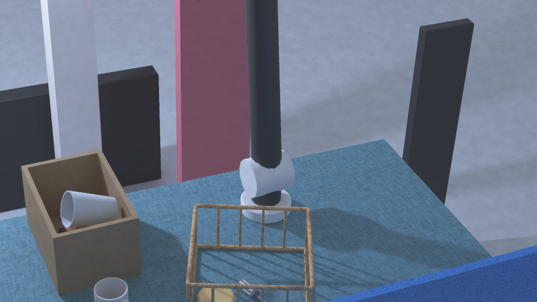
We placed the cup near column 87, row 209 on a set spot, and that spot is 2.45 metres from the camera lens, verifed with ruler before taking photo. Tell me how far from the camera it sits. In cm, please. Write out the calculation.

Depth = 245.0 cm (given)
Answer: 245.0 cm
